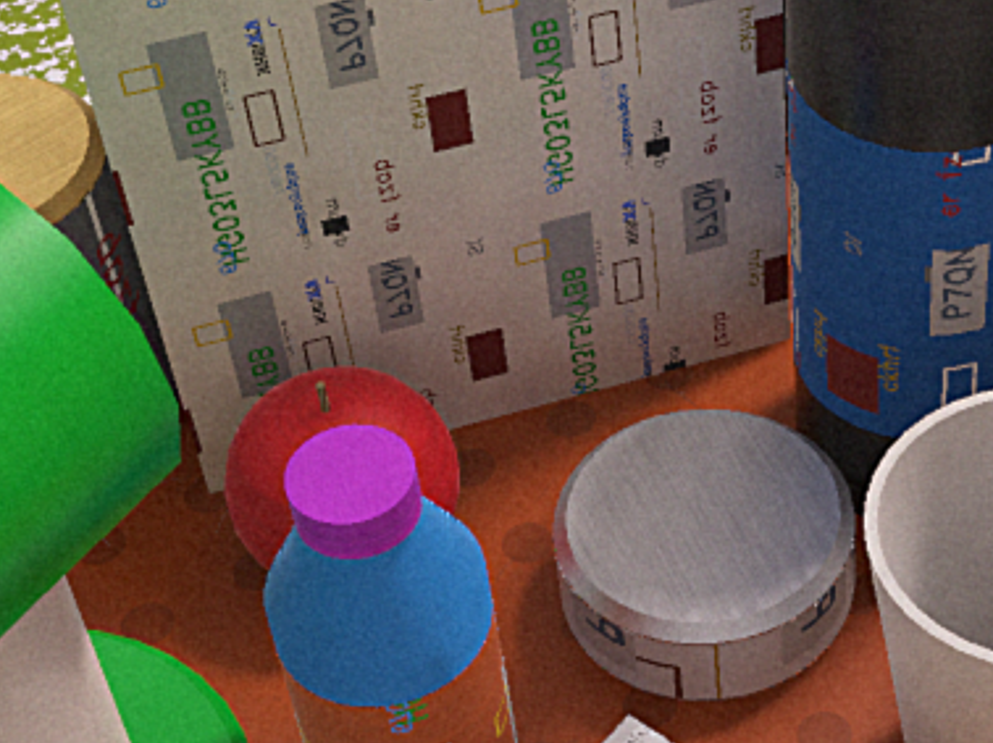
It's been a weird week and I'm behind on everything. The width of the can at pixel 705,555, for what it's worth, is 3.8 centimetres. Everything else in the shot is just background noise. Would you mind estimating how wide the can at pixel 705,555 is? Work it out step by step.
True span ≈ 3.8 cm, as given
So the width is 3.8 cm.
